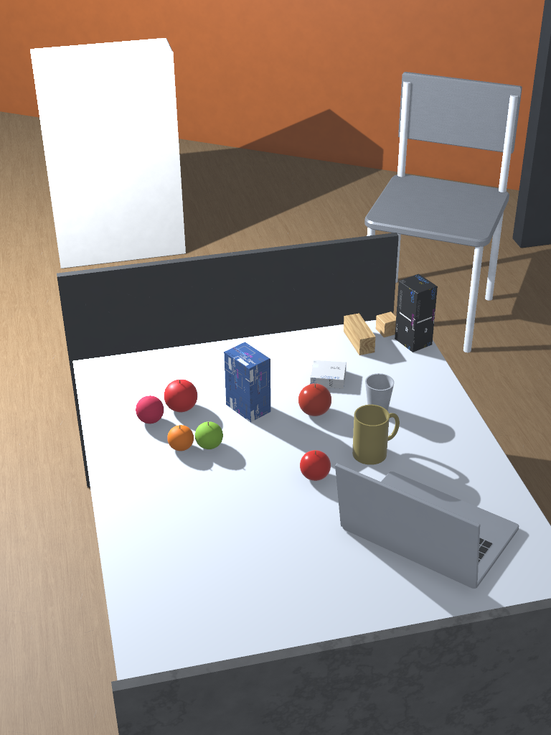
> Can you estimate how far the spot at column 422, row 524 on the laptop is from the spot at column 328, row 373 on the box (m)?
0.68
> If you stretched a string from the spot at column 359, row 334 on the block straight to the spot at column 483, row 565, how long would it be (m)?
0.81
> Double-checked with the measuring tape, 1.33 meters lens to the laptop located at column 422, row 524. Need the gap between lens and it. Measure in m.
1.33
